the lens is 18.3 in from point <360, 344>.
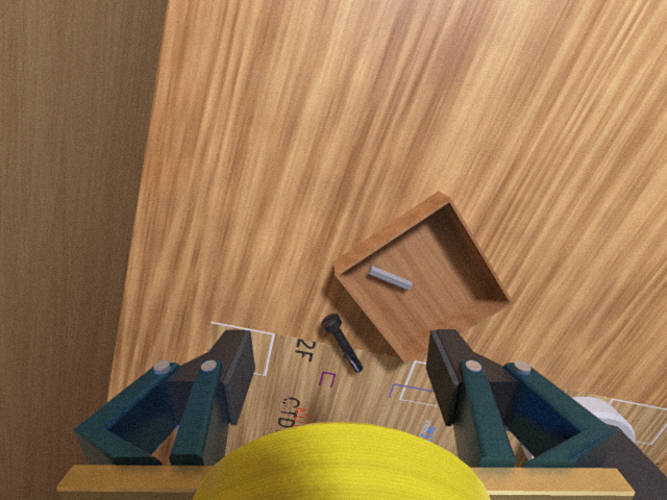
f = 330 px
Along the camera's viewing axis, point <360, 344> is 18.3 in out.
